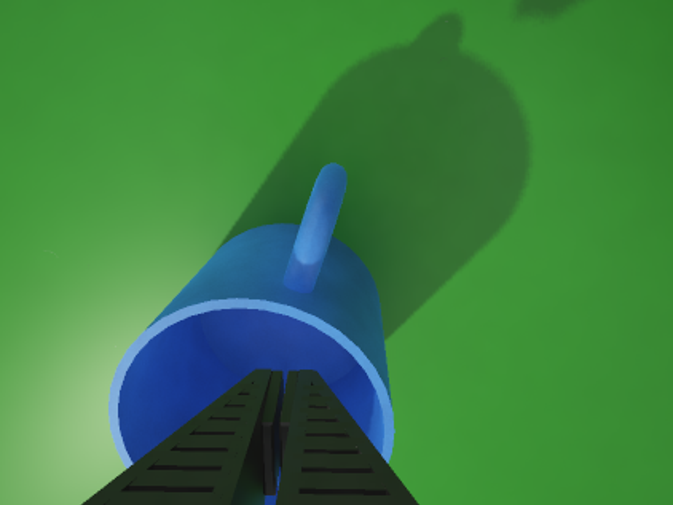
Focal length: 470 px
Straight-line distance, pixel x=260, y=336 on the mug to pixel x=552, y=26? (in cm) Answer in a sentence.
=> The Euclidean distance from pixel x=260, y=336 on the mug to pixel x=552, y=26 measures 18.2cm.
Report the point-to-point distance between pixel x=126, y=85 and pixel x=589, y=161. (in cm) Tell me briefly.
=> Straight-line distance, pixel x=126, y=85 to pixel x=589, y=161: 19.8cm.
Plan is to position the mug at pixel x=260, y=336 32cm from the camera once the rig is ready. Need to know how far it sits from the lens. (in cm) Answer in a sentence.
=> Measured from the camera, the mug at pixel x=260, y=336 is 22.8cm away.
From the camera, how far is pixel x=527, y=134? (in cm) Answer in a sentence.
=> Pixel x=527, y=134 is at a depth of 19.8cm.
